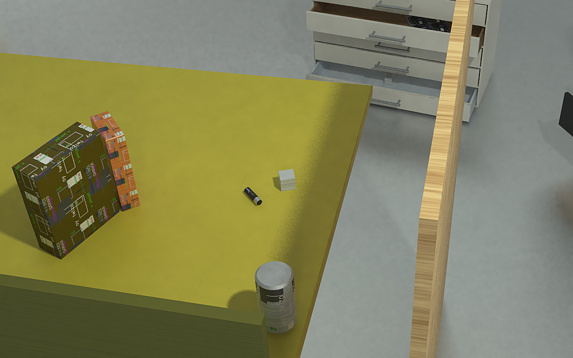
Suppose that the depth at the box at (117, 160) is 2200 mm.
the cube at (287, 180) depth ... 2316 mm
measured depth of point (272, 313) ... 1899 mm
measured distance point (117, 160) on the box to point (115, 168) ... 25 mm
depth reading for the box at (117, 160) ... 2200 mm
